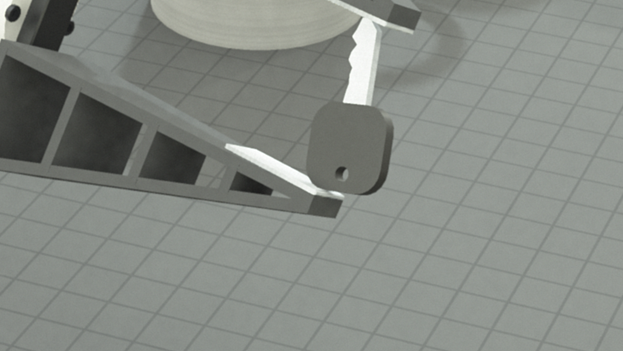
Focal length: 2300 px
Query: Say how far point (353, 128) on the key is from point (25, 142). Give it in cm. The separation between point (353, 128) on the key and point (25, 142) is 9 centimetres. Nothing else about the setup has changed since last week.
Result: 9 centimetres.
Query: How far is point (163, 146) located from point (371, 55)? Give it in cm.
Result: 5.2 centimetres.
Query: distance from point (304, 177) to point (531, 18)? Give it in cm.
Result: 26.8 centimetres.
